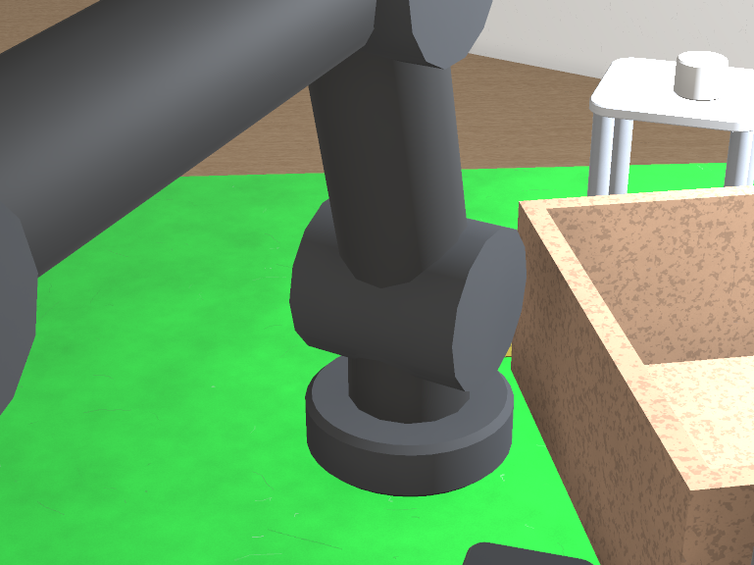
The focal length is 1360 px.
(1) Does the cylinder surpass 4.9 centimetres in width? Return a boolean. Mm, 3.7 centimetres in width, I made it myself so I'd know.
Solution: false
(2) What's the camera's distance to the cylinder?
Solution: Depth: 101.7 centimetres.
